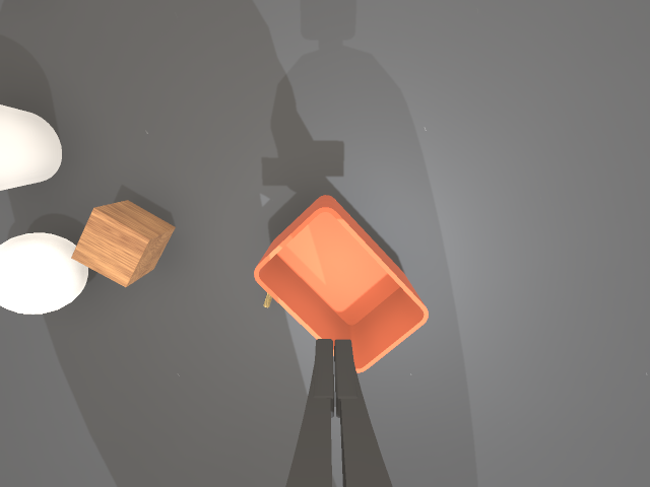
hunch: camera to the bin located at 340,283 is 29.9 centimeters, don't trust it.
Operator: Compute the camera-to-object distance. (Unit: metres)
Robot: 0.27m
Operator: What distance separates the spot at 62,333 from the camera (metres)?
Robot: 0.287m
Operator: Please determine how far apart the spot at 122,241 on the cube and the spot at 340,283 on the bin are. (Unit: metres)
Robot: 0.154m
